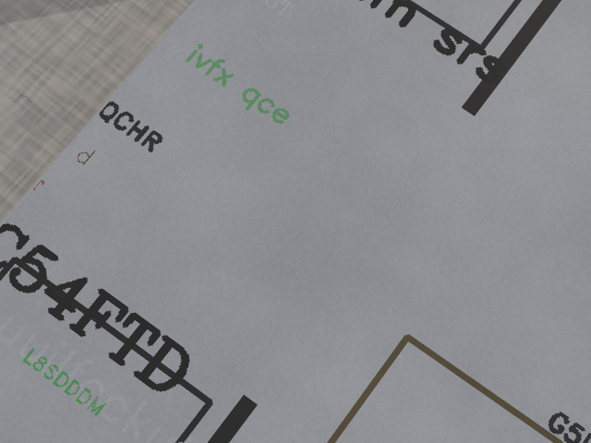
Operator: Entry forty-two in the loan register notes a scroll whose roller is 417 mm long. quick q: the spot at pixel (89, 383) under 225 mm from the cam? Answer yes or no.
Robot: no
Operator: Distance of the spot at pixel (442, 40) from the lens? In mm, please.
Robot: 305
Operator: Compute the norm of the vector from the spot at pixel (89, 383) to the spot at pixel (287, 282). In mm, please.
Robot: 48
